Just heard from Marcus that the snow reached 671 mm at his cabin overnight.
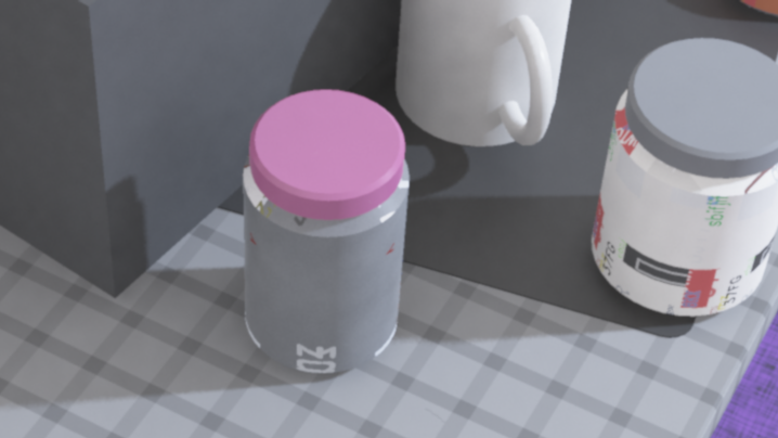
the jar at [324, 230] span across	65 mm
